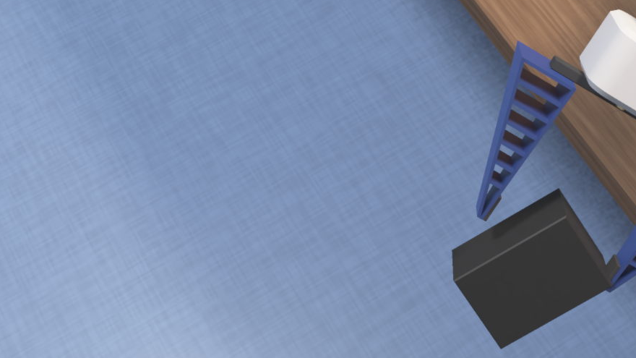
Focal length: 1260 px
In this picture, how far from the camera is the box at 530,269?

The depth is 68.6 centimetres.

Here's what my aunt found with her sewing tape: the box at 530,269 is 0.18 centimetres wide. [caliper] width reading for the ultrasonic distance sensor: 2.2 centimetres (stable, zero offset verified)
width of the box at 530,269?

0.18 centimetres can't be right. It looks like about 7.5 centimetres.

